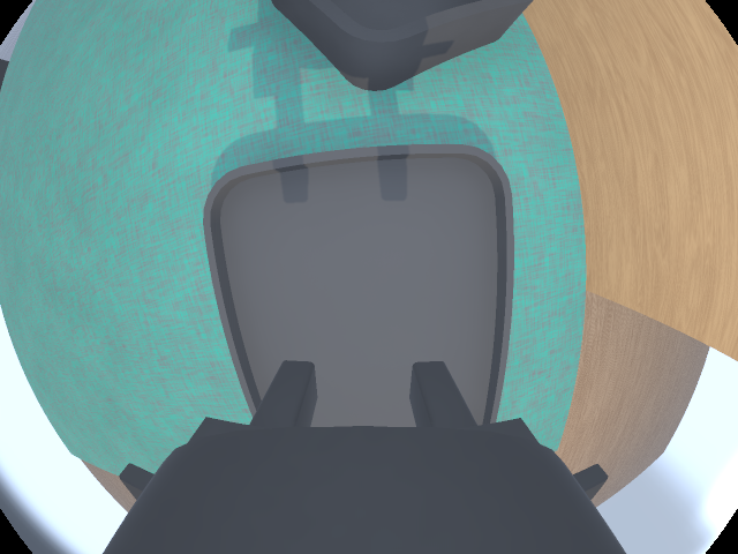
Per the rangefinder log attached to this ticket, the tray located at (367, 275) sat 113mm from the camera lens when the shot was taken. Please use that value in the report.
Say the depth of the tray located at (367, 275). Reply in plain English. Seen from the camera, the tray located at (367, 275) lies at a depth of 113mm.
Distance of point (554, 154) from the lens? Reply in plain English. The depth of point (554, 154) is 105mm.
